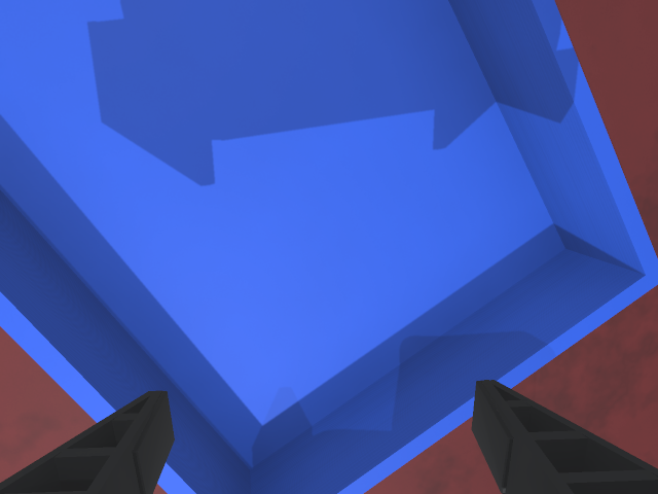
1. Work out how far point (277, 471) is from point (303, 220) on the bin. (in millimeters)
120 mm
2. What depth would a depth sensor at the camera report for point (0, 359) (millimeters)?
197 mm
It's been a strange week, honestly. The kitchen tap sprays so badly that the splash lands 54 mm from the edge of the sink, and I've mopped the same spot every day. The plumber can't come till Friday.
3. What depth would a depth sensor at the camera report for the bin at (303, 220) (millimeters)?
207 mm
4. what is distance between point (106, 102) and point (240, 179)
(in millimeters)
59 mm
